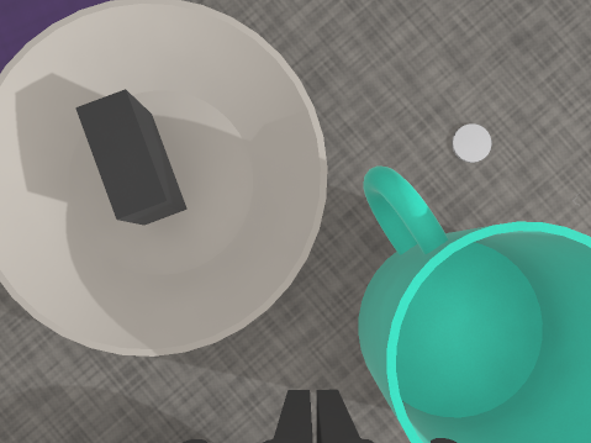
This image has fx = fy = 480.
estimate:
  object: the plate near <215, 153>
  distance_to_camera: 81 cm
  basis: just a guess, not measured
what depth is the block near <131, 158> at 19.9 cm
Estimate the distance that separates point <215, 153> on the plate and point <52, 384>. 13.5 cm
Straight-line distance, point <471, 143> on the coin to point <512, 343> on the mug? 9.7 cm
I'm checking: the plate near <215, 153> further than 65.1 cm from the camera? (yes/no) no
